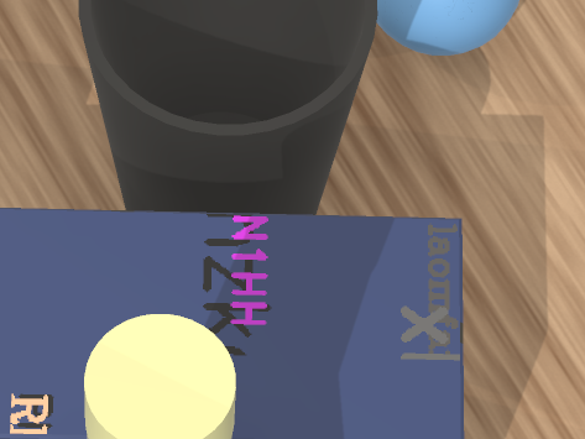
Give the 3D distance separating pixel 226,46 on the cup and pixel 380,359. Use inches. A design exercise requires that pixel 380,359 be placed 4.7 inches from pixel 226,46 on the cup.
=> 5.4
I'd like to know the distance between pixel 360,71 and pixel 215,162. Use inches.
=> 1.6
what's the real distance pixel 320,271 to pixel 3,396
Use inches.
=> 3.2
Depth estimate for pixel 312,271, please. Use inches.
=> 41.1
